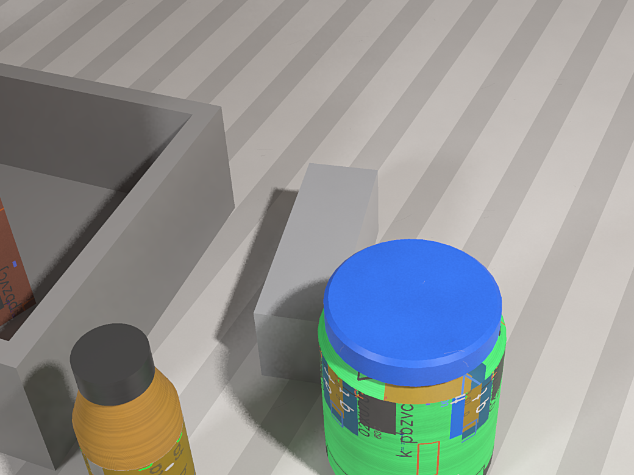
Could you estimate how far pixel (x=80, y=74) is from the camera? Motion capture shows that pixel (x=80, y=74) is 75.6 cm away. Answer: 75.6 cm
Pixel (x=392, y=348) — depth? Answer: 40 cm
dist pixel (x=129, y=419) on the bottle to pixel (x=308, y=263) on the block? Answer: 15.6 cm
